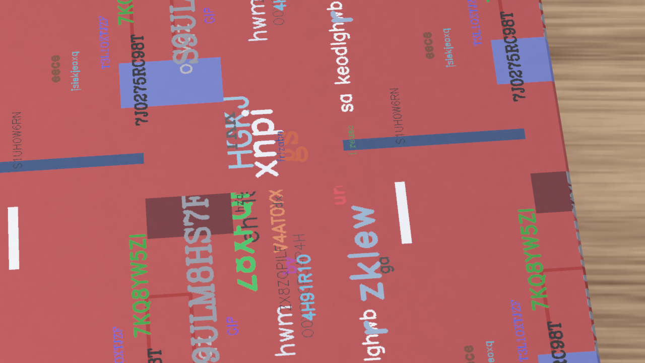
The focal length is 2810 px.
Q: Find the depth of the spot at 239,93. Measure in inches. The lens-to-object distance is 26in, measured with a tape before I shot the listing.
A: 26in.
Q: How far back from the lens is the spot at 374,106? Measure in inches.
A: The depth is 25.9in.
